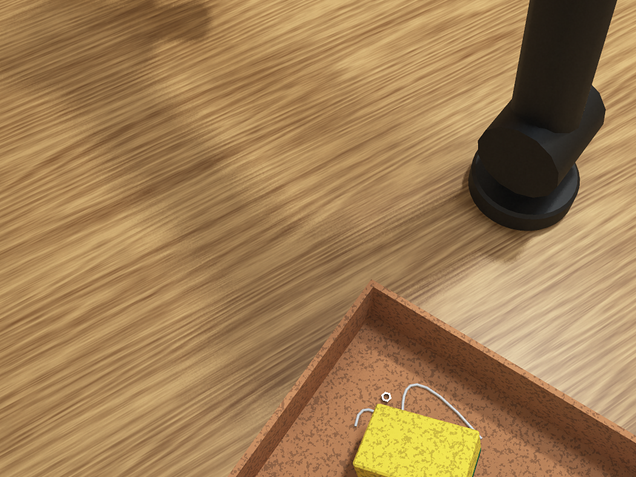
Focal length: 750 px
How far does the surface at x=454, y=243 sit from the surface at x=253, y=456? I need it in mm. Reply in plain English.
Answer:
The distance is about 358 mm.
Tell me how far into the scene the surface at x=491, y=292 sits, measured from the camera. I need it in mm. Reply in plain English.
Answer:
It's roughly 870 mm from the lens.
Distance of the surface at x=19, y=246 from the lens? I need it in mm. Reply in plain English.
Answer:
It's 913 mm away.
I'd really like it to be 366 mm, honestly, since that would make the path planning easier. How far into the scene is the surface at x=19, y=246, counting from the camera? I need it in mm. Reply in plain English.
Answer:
That's 913 mm.
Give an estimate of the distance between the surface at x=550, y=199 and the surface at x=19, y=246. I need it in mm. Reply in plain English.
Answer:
Estimated: 642 mm.
